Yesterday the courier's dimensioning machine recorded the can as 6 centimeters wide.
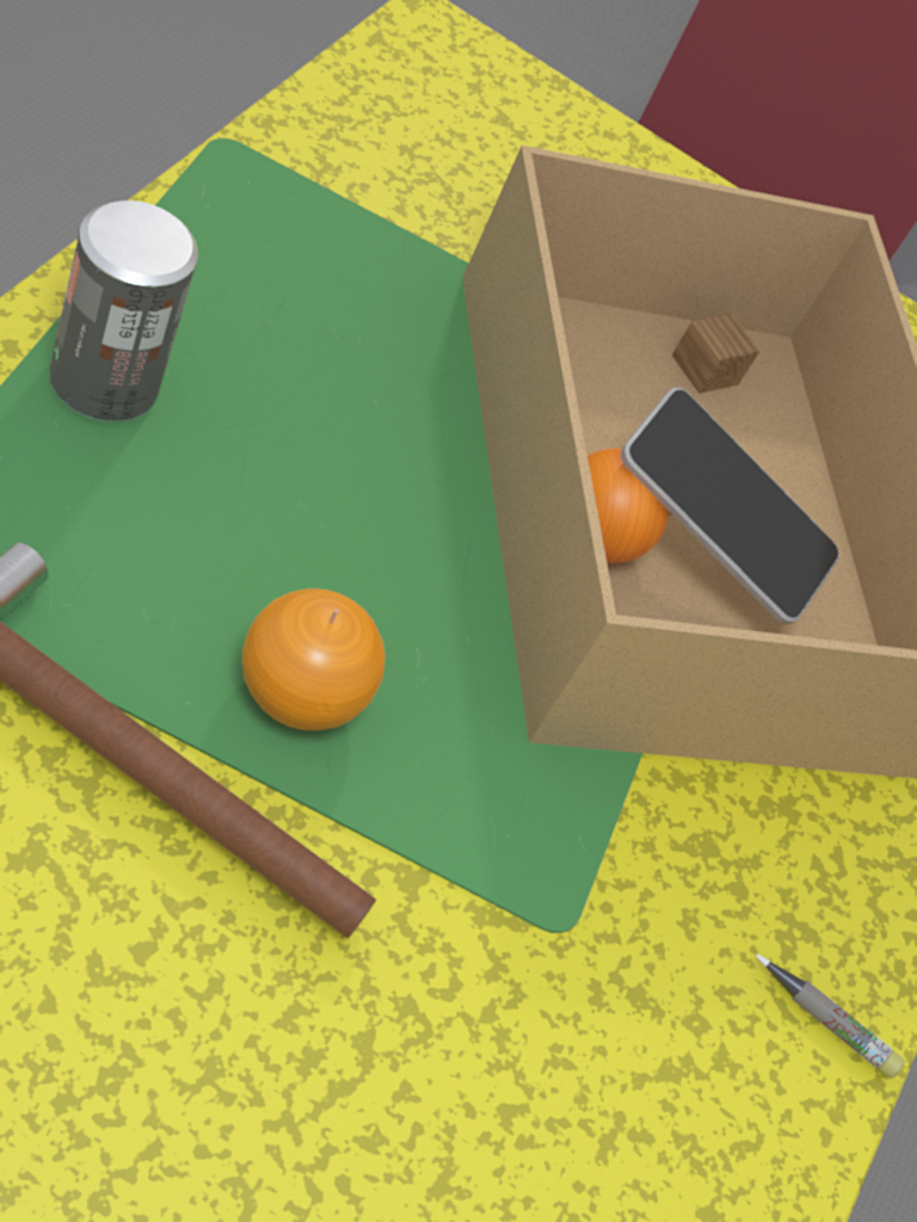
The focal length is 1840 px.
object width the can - 6 centimeters
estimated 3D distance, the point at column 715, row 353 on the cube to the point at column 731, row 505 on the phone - 16 centimeters
